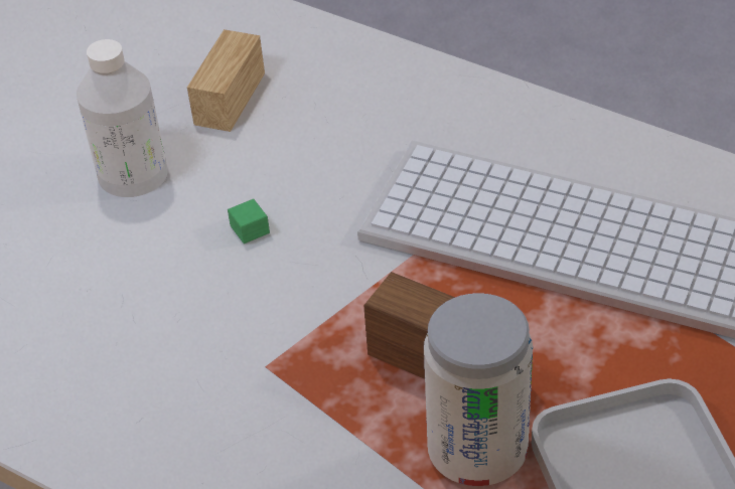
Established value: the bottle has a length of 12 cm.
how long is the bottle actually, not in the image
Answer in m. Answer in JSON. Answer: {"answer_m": 0.12}
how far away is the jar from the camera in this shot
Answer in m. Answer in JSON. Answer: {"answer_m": 0.824}
